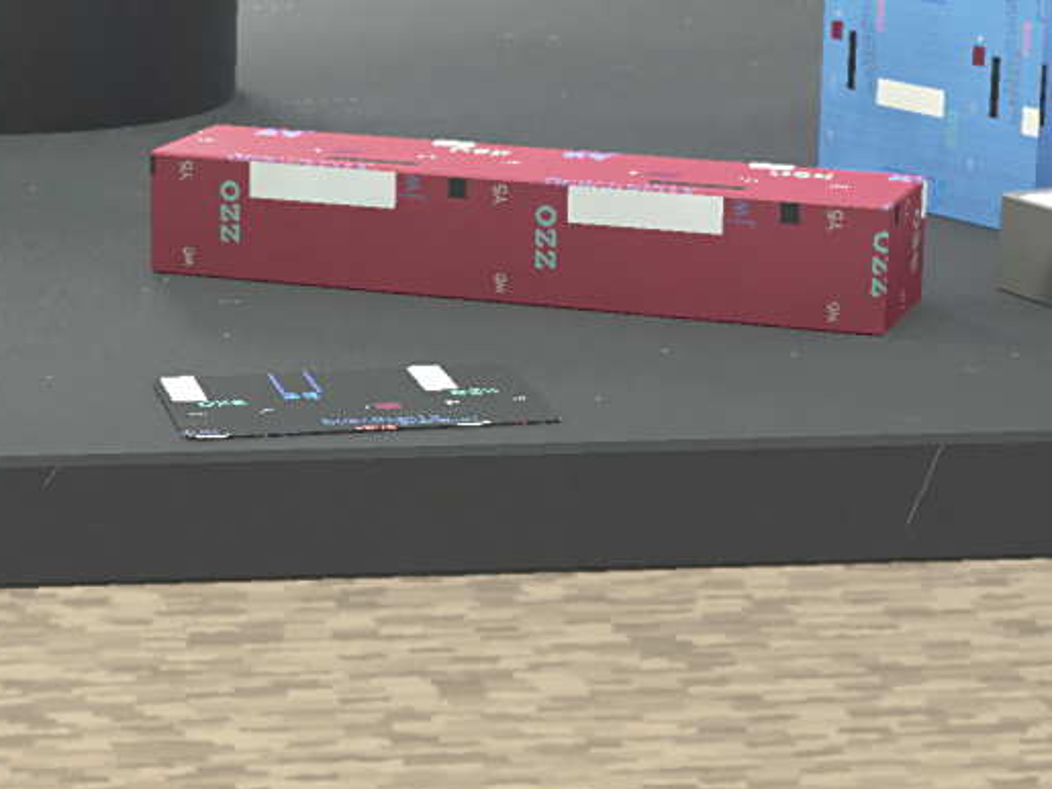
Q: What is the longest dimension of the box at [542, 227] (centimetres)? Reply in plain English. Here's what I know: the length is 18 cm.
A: The span of the box at [542, 227] along its longest direction is 18 cm.
